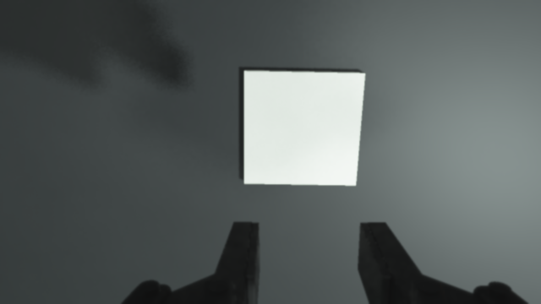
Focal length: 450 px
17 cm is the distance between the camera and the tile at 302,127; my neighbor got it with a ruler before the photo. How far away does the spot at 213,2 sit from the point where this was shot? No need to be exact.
Approximately 16 cm
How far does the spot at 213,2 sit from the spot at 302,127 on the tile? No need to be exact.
Approximately 6 cm
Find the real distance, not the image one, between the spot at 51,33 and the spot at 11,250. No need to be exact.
Approximately 9 cm
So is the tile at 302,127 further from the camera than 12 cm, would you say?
Yes
